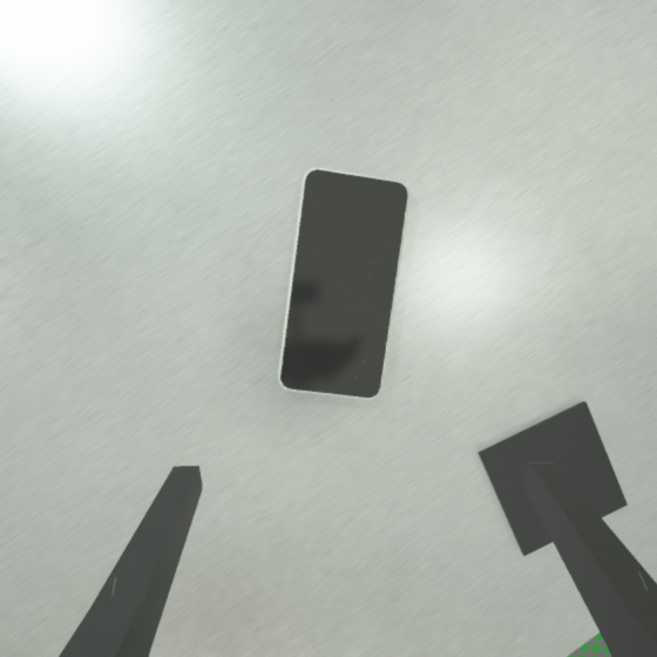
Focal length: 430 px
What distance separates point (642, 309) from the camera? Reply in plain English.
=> In camera coordinates, point (642, 309) has a depth of 13.2 inches.
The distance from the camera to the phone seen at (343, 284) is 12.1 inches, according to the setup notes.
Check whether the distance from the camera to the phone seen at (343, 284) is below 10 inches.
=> No.
